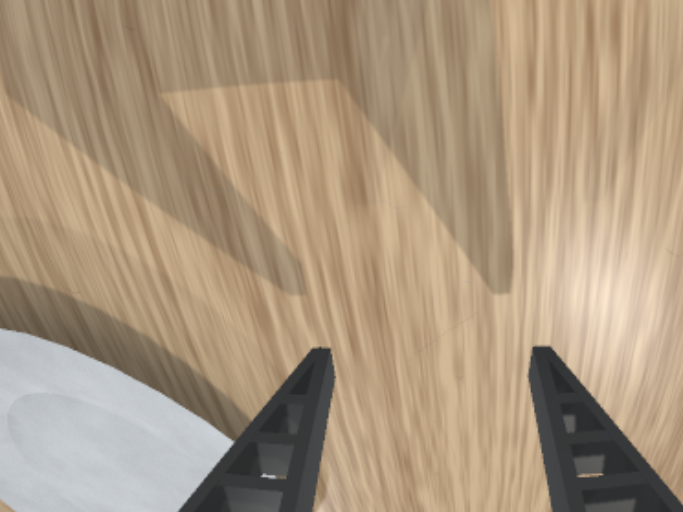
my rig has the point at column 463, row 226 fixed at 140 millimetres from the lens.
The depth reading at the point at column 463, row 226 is 140 millimetres.
